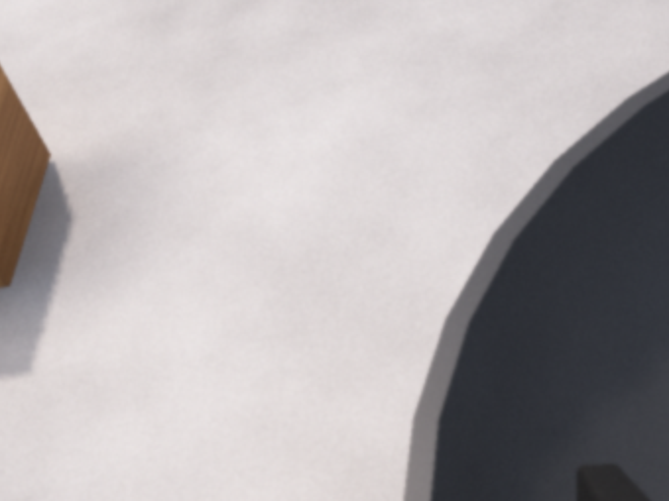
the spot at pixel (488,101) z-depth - 9.1 inches
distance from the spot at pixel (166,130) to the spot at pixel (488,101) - 2.9 inches
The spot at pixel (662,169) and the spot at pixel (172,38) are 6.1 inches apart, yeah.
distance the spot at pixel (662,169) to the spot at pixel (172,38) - 6.1 inches
